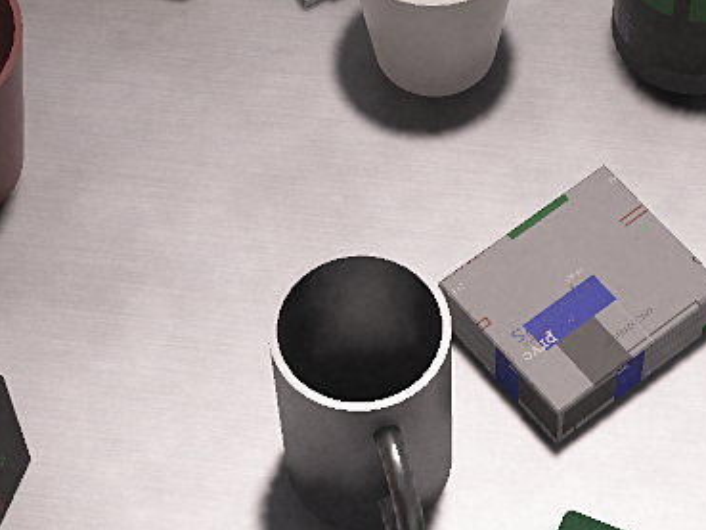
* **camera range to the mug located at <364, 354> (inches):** 40.4
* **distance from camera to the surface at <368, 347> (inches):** 40.2
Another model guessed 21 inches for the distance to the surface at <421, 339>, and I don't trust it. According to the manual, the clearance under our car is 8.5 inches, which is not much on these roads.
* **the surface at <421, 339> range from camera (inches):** 39.2
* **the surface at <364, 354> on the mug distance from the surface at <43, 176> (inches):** 6.8
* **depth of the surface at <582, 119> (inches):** 43.7
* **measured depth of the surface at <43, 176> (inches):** 43.6
